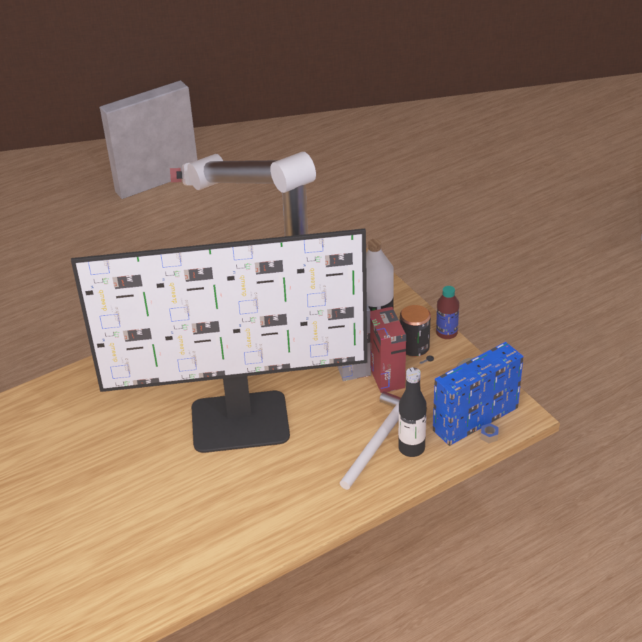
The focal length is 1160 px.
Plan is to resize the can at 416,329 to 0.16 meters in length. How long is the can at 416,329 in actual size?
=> 0.13 meters
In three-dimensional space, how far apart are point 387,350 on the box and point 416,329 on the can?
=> 0.14 meters
